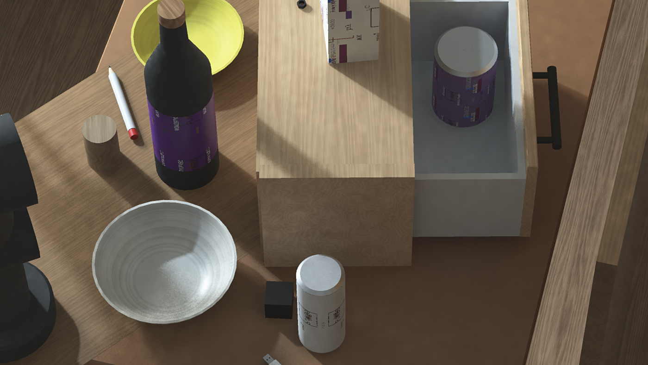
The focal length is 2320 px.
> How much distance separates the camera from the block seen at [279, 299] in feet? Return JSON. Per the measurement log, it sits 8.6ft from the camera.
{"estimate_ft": 8.6}
